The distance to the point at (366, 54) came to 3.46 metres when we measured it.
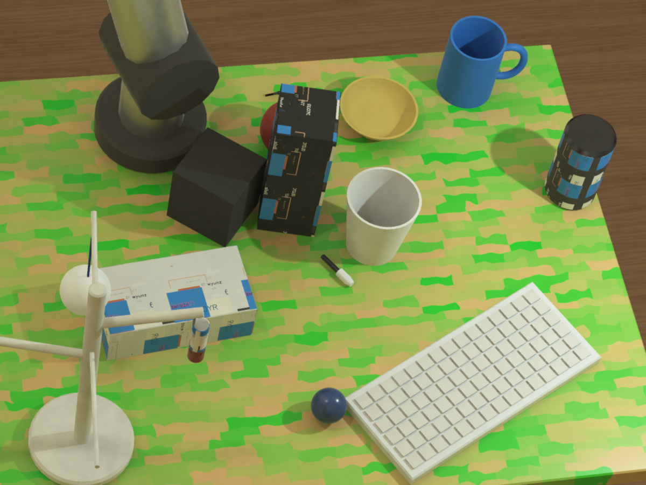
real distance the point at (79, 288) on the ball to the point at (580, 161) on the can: 0.56 metres
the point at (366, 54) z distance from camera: 3.46 metres
